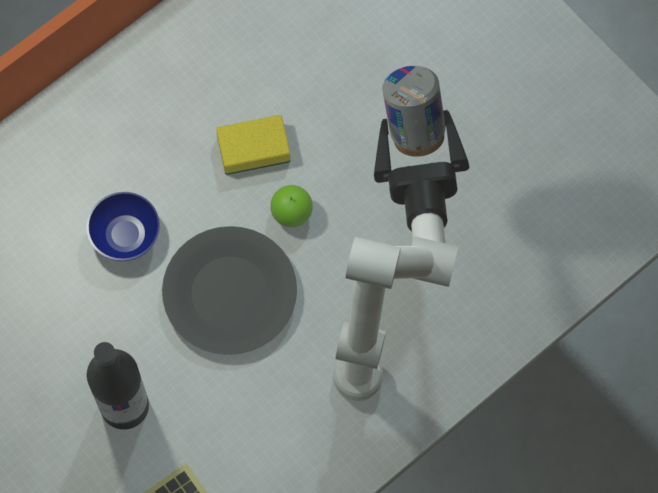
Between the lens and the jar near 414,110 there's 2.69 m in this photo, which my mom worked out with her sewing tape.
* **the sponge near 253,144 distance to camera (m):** 2.97
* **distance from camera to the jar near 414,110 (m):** 2.69
